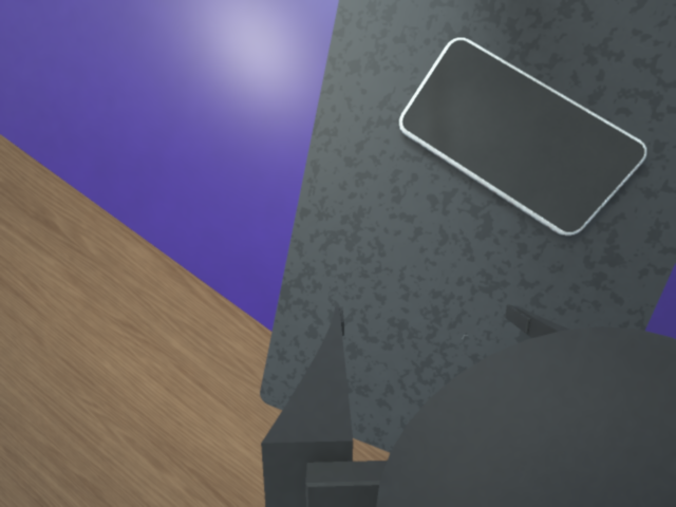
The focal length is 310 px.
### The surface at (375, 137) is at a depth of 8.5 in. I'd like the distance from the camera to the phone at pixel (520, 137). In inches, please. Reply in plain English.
Along the camera's viewing axis, the phone at pixel (520, 137) is 7.4 in out.

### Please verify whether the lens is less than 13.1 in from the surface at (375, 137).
yes

